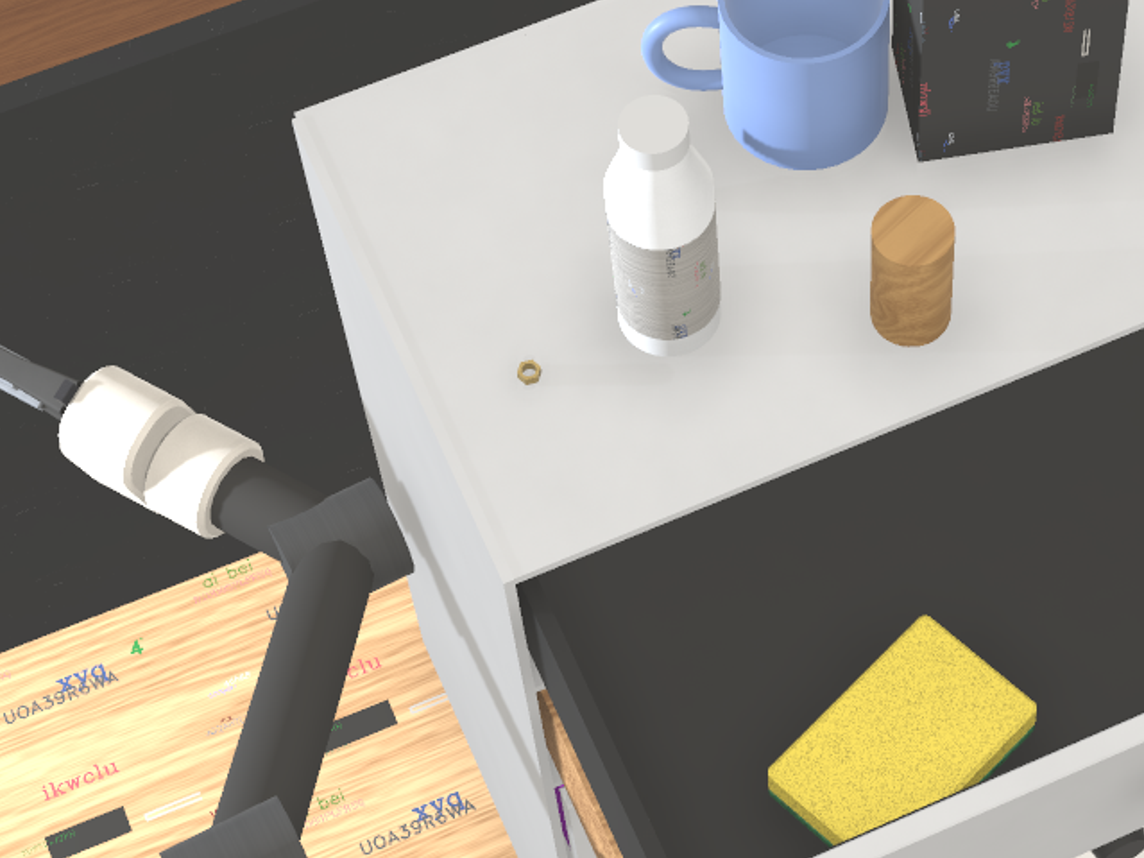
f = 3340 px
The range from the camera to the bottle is 1.43 m.
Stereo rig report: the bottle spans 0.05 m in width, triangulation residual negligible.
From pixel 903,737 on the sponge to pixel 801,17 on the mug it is 0.38 m.
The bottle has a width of 0.05 m.
